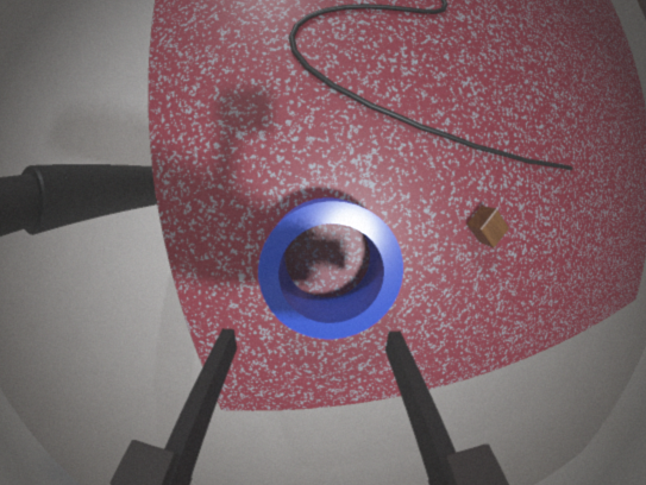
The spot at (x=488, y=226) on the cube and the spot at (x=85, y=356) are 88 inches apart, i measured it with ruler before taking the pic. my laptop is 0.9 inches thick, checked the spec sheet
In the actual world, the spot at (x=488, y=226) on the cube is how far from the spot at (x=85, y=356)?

88 inches

